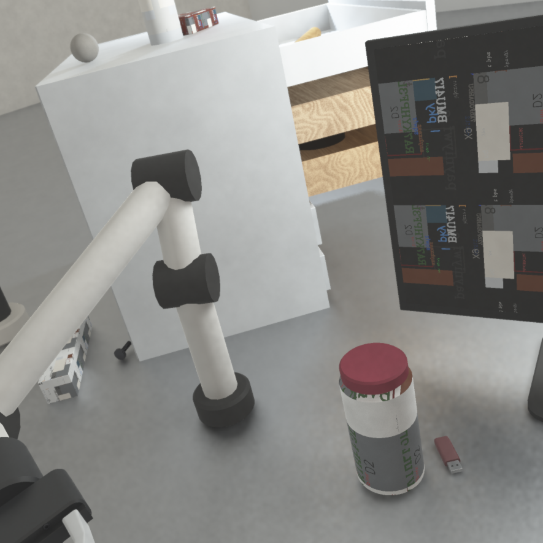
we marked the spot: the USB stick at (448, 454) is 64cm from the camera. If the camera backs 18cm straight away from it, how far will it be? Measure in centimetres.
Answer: 82
